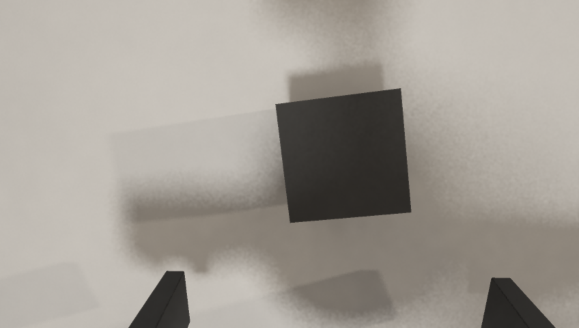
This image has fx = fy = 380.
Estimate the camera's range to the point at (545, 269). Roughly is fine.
5 inches
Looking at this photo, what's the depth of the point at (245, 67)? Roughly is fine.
5 inches
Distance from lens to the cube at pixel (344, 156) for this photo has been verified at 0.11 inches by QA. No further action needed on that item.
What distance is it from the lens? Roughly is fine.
That 0.11 inches doesn't fit this picture. I'd estimate 4 inches.
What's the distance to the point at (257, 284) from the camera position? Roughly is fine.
5 inches
